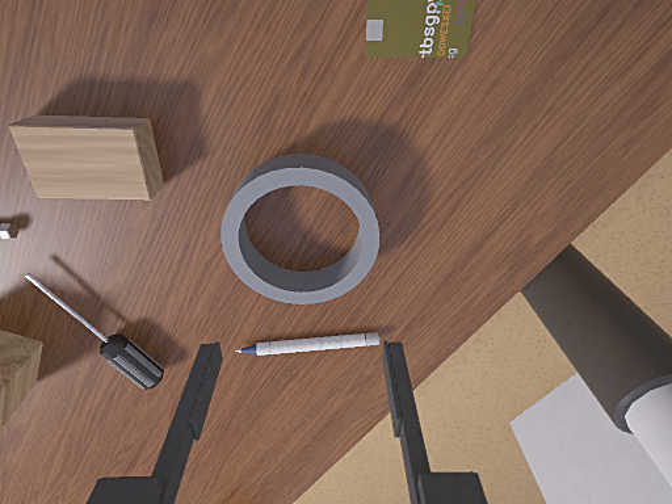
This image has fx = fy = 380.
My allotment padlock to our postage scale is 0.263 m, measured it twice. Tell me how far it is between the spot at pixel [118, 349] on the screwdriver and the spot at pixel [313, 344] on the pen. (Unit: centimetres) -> In the real scene, the spot at pixel [118, 349] on the screwdriver and the spot at pixel [313, 344] on the pen are separated by 14.5 cm, point to point.
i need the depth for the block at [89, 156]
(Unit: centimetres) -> The distance between the lens and the block at [89, 156] is 20.4 cm.
